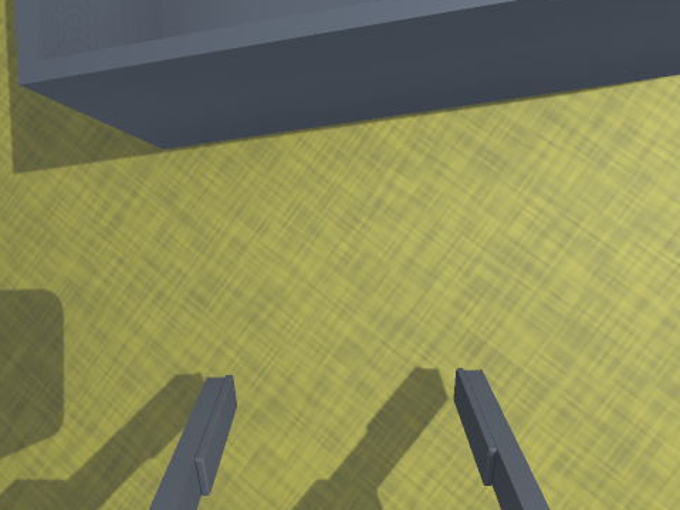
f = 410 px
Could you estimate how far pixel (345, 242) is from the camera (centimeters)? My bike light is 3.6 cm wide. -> ~15 cm.
